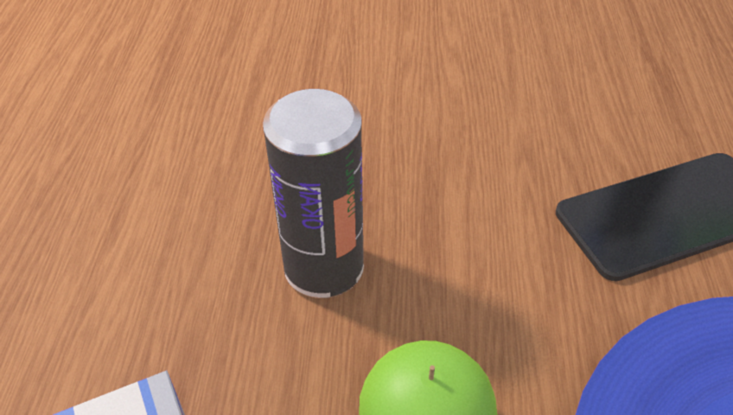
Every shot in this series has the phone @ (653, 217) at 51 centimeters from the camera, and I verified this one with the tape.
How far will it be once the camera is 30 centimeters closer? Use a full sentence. That would be 21 centimeters.
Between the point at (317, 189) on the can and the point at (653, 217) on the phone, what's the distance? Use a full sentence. From the point at (317, 189) on the can to the point at (653, 217) on the phone it is 25.3 centimeters.
